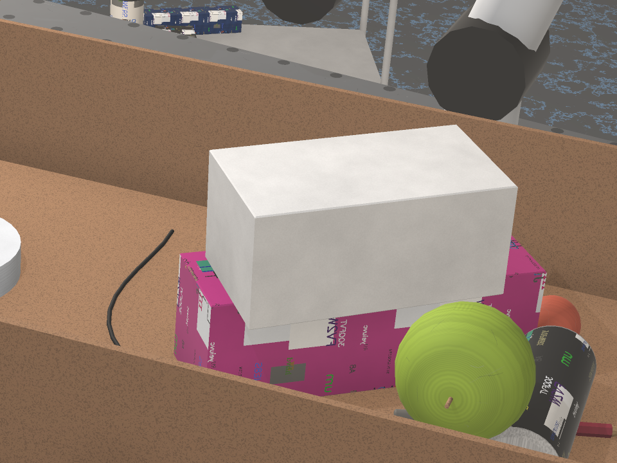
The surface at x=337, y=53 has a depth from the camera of 315 cm.
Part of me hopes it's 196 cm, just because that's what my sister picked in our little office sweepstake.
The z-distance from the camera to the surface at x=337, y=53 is 315 cm.
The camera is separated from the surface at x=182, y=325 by 106 cm.
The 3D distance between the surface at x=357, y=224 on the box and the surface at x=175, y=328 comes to 20 cm.
